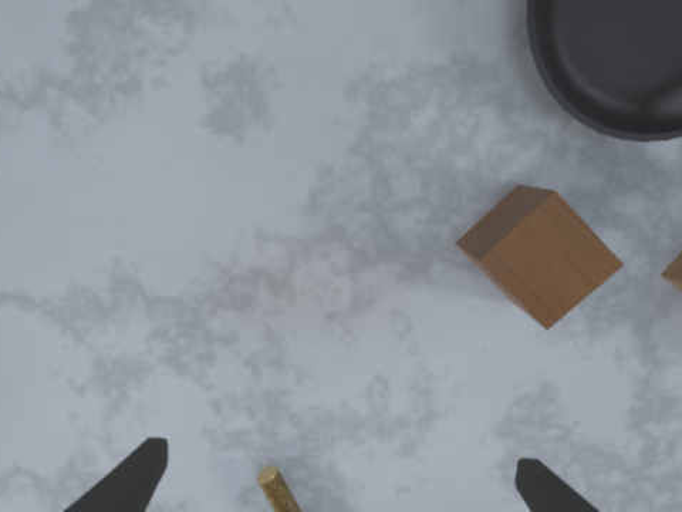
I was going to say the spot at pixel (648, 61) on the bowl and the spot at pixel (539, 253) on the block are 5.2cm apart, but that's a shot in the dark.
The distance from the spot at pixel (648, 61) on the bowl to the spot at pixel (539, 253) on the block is 9.5cm.
